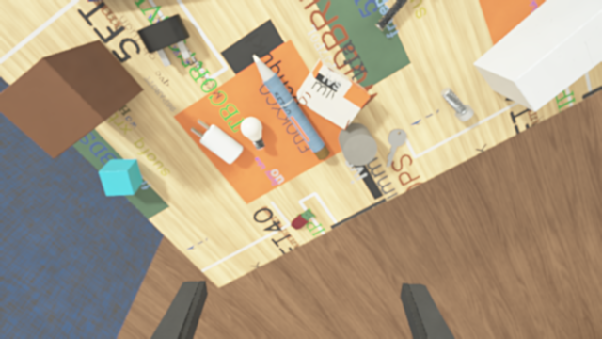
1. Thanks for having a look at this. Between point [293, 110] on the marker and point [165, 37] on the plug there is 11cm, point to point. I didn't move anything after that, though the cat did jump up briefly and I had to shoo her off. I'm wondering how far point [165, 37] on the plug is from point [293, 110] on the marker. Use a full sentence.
Point [293, 110] on the marker and point [165, 37] on the plug are 11cm apart.
